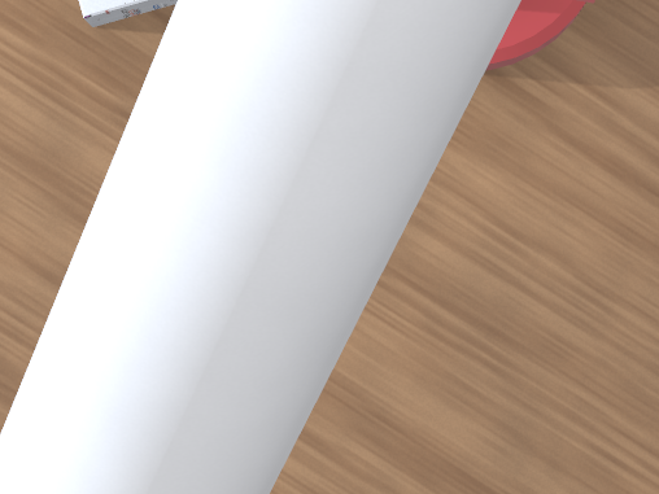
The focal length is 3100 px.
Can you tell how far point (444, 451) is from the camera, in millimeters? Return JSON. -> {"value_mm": 1091}
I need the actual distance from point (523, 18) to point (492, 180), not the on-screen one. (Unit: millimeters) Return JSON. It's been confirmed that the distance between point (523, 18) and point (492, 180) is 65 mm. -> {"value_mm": 65}
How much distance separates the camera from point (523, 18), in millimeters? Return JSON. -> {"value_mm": 1058}
